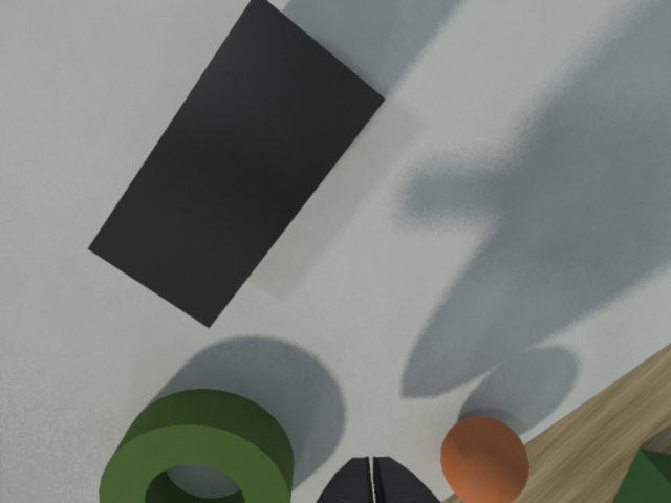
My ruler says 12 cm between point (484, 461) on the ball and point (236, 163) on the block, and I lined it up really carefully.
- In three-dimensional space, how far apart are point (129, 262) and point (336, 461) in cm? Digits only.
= 11.4
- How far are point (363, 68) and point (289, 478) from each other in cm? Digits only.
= 13.8
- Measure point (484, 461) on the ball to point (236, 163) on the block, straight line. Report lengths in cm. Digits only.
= 12
